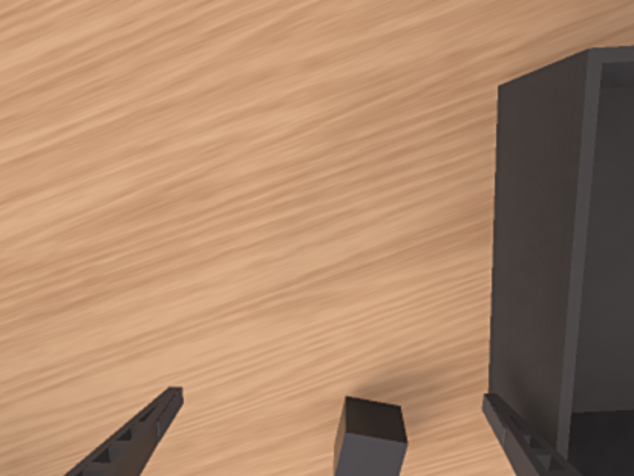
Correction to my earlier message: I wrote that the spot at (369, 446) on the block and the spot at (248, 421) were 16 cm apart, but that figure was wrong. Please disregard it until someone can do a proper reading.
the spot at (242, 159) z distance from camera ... 15.8 cm
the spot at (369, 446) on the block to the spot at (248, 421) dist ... 5.6 cm
